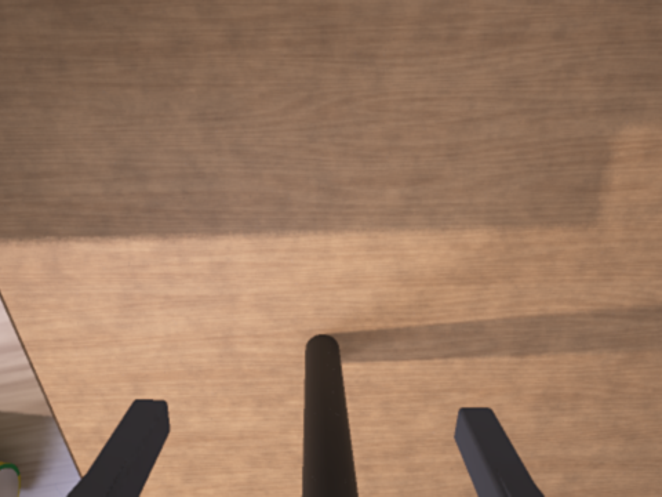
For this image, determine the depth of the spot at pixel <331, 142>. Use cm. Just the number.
90.3

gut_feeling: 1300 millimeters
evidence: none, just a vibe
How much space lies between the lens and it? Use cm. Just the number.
90.3

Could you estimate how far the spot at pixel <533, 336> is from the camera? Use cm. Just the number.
107.3

